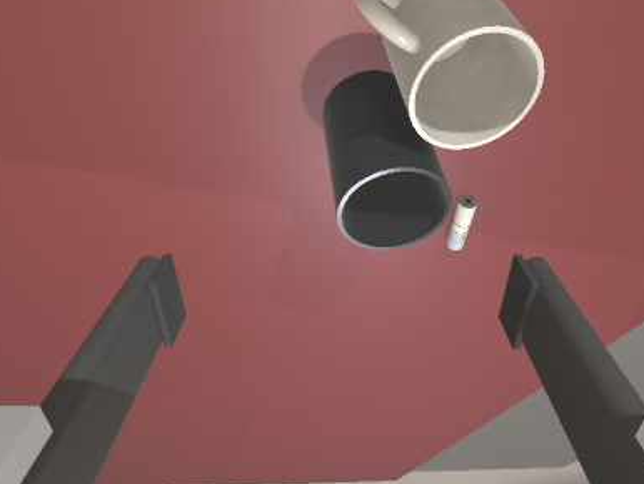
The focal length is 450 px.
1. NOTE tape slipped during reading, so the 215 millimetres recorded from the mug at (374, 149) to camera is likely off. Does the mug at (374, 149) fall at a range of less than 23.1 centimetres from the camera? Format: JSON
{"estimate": false}
